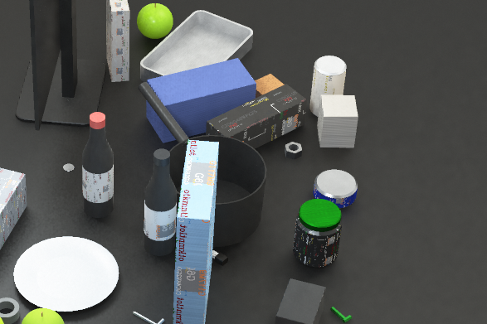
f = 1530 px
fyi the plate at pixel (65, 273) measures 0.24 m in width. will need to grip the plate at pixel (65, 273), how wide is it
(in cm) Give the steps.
True size = 24.0 cm, as given
So the width is 24.0 cm.
